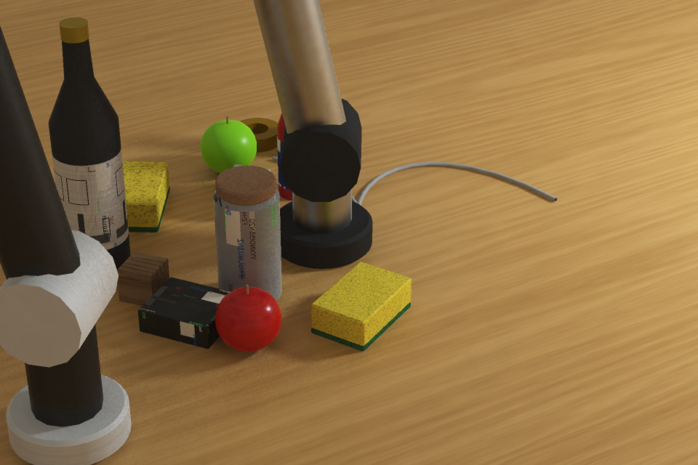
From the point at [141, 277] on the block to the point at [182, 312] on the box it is 0.07 m.
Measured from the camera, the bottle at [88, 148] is 1.55 m away.
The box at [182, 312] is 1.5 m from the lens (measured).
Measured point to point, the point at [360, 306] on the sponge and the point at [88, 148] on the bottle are 0.33 m apart.
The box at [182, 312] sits 1.5 m from the camera.
